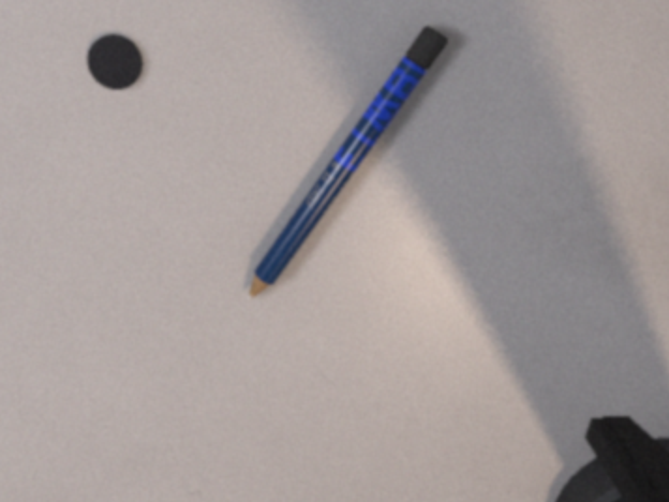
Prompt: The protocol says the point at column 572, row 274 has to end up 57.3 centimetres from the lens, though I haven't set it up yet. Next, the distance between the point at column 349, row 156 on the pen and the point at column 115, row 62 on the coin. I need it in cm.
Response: about 8.9 centimetres

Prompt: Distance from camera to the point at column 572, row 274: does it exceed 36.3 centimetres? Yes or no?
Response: no

